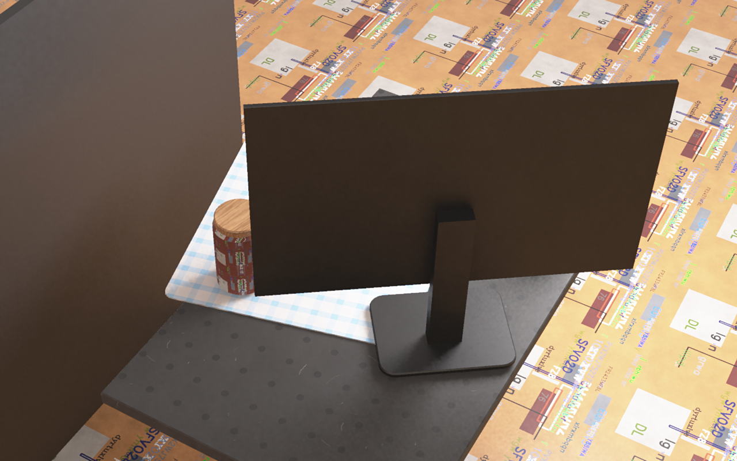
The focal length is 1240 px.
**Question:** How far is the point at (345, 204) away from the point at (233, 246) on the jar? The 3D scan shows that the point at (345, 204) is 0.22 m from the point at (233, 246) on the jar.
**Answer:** 0.22 m

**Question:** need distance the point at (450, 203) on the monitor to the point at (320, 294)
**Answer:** approximately 0.29 m

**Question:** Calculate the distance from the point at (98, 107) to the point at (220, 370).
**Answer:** approximately 0.48 m

